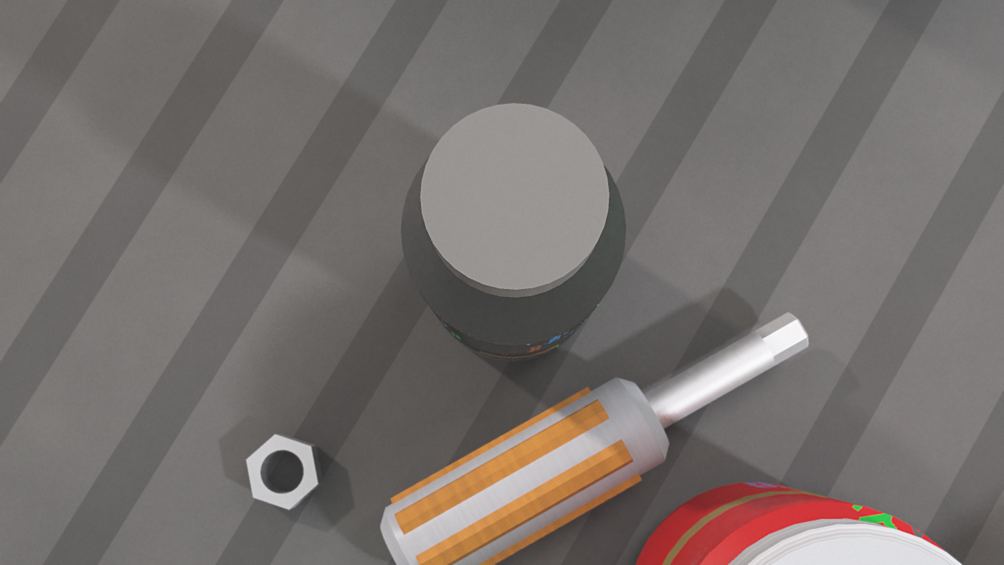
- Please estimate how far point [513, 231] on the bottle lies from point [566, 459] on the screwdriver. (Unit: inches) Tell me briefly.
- That's roughly 4 inches.
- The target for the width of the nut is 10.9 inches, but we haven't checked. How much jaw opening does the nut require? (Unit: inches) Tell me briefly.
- The nut: about 0.7 inches.
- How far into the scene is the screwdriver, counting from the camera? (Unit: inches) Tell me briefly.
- It's about 11.2 inches away.
